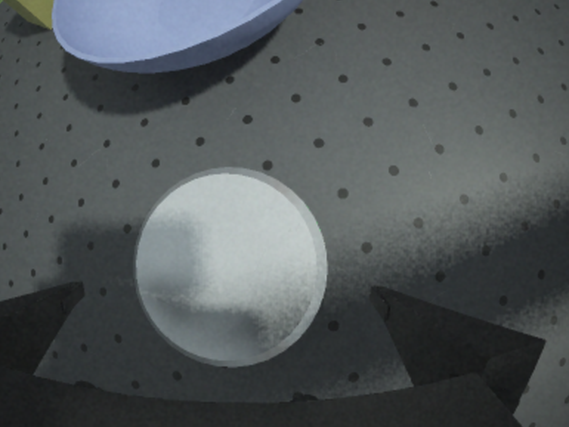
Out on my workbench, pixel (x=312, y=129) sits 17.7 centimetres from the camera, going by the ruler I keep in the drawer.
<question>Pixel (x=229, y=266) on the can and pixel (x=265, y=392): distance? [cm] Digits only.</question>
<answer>7.8</answer>
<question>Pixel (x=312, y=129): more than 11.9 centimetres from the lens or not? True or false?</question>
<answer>true</answer>
